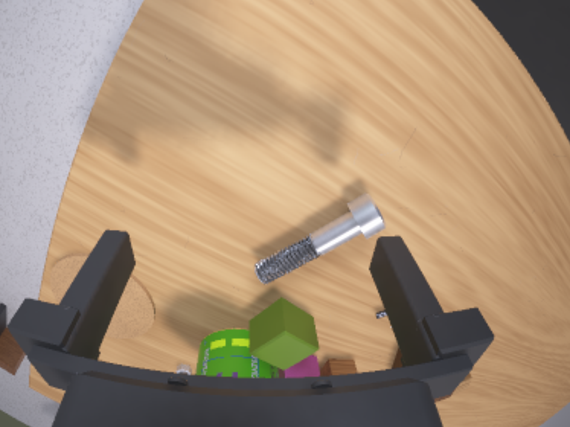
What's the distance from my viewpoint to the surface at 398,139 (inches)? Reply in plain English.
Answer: 7.1 inches, roughly.
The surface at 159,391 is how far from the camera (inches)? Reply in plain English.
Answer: Close to 2.4 inches.
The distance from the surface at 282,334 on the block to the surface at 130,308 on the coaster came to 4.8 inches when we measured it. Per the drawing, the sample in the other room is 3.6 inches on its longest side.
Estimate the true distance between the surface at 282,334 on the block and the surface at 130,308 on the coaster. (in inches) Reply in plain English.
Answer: I'll go with the given 4.8 inches.
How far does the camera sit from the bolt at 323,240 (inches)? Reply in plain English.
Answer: 7.4 inches from the camera.
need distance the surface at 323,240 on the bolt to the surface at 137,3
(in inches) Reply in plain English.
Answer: I get 39.1 inches.
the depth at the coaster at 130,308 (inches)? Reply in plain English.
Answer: It's 8.9 inches away.
